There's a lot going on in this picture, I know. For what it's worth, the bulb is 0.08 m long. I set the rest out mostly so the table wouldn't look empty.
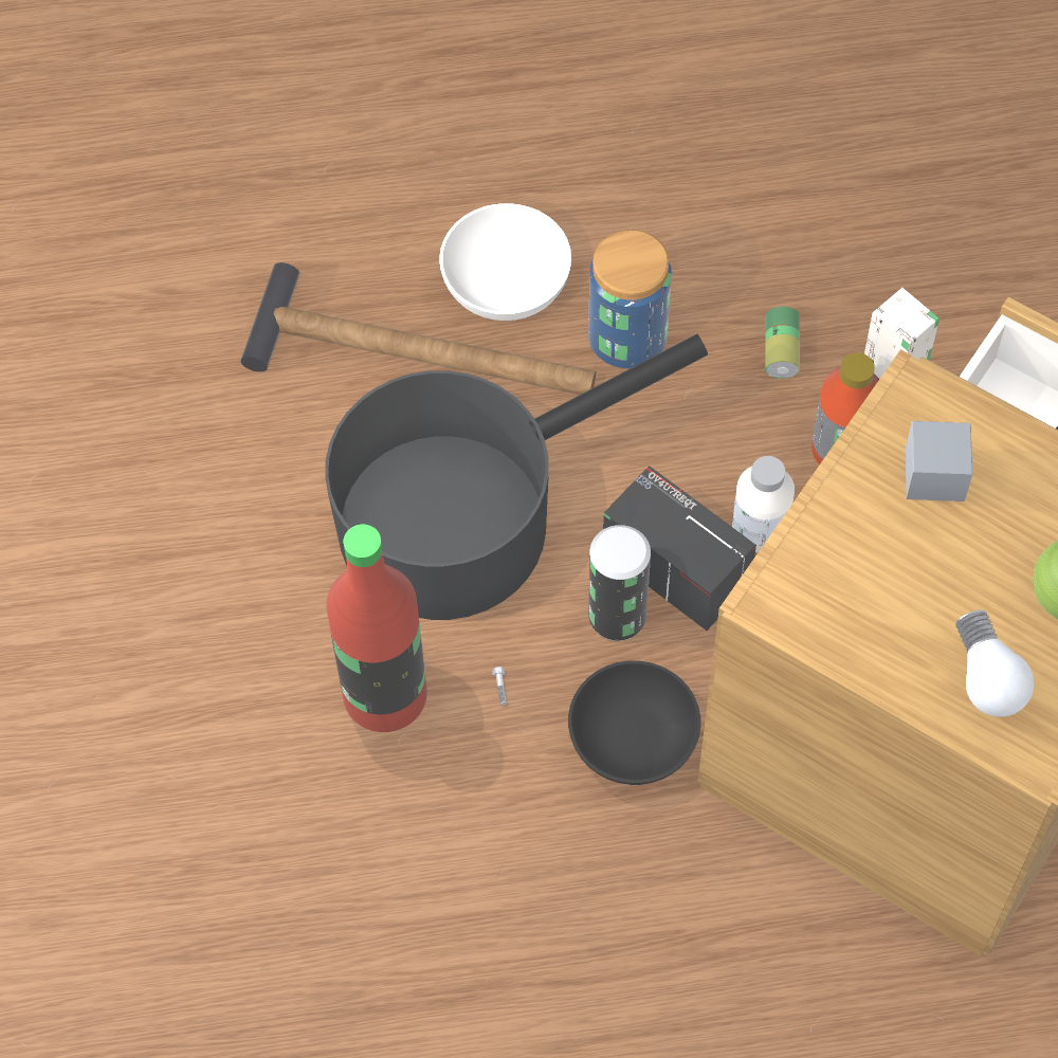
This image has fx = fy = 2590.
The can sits 2.36 m from the camera.
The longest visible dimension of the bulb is 0.08 m.
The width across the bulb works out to 0.04 m.
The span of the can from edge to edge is 0.05 m.
